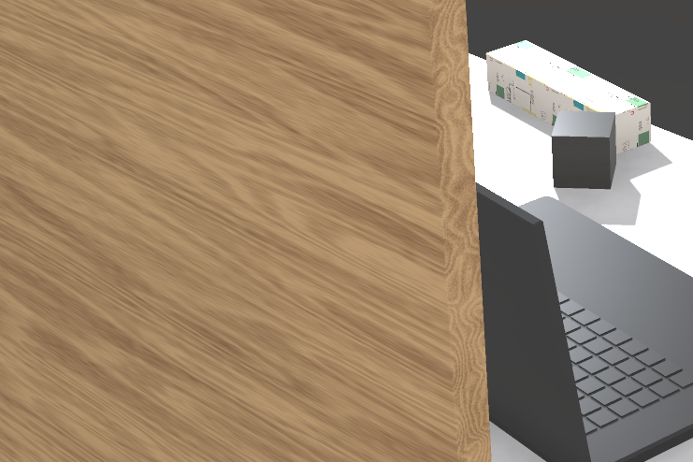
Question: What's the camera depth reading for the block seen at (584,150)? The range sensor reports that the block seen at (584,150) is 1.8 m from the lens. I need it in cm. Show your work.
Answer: Depth ≈ 180.0 cm (as stated)
Answer: 180.0 cm
